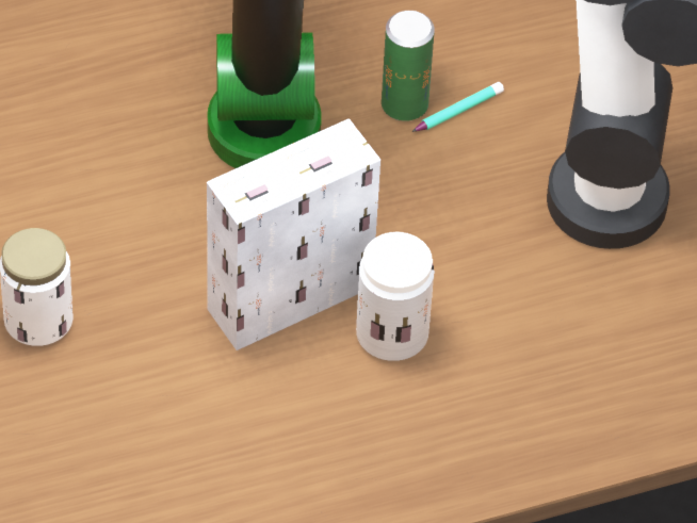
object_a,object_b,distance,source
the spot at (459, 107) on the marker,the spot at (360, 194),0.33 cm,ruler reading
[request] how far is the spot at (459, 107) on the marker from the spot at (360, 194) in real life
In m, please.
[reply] That 0.33 cm doesn't fit this picture. I'd estimate 0.33 meters.
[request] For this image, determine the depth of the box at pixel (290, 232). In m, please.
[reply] 3.36 meters
